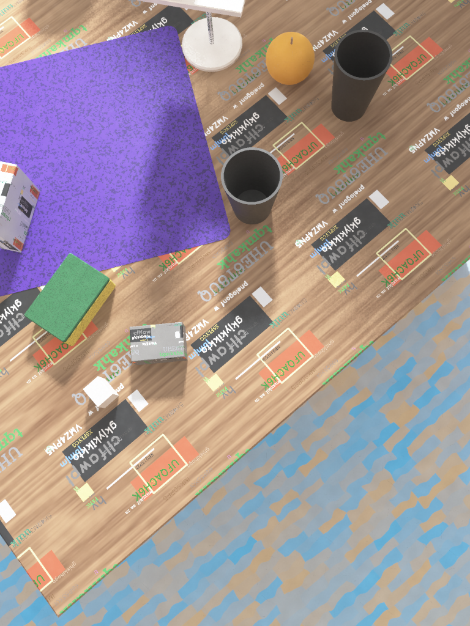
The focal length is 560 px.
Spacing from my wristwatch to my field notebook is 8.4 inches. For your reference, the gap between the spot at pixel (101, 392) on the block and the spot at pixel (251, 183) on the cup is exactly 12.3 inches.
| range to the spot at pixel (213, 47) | 29.7 inches |
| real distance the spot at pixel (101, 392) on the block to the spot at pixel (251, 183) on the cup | 12.3 inches |
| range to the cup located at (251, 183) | 27.6 inches |
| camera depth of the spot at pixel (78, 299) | 25.9 inches |
